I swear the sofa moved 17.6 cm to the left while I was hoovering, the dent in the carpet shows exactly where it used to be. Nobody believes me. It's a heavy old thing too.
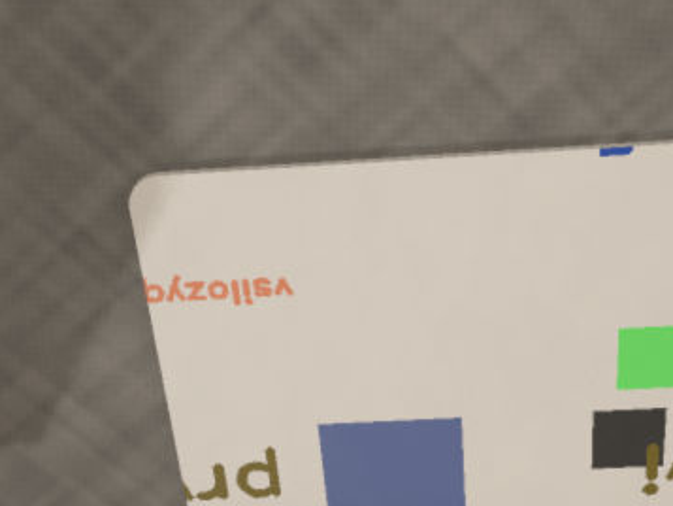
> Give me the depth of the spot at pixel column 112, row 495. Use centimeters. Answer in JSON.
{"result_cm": 14}
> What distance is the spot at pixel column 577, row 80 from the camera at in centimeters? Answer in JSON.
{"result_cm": 11.4}
